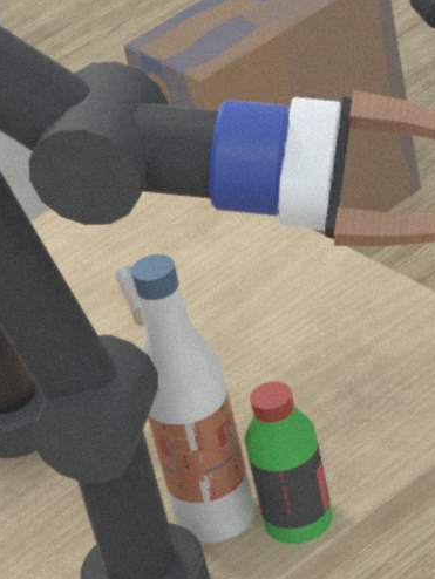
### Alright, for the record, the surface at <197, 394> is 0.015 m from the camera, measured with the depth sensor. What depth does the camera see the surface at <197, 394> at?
Roughly 1.49 m. The 0.015 m figure must have the wrong number or unit.

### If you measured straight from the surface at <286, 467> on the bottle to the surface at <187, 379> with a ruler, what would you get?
approx 0.1 m

